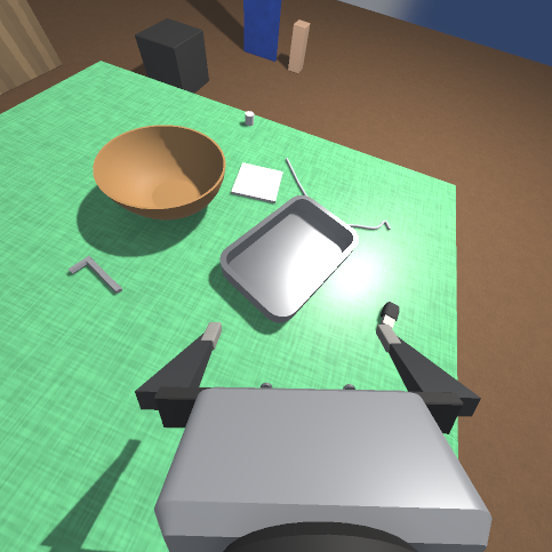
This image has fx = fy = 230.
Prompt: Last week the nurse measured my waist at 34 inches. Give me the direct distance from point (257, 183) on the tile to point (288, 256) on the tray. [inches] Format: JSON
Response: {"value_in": 6}

